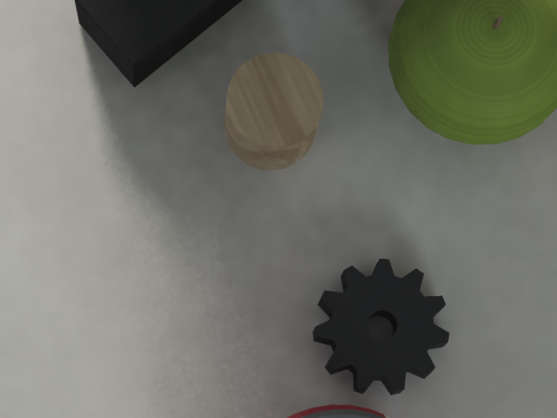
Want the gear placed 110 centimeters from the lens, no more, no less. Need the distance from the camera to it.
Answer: The distance between the lens and the gear is 76.2 centimeters.
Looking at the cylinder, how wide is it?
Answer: The true width of the cylinder is 3.8 centimeters.
